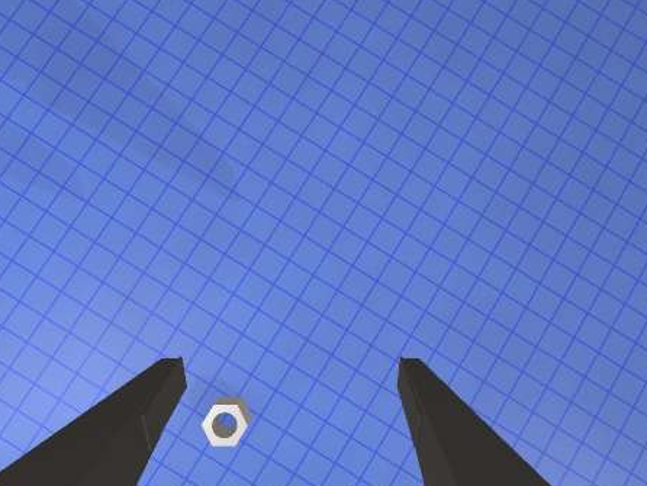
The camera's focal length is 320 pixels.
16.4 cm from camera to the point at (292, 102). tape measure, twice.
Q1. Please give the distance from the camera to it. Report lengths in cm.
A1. 16.4

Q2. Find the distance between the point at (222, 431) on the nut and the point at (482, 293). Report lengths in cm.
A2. 13.8

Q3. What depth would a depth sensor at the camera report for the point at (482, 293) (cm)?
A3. 15.6

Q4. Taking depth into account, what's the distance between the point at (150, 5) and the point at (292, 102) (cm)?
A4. 8.7

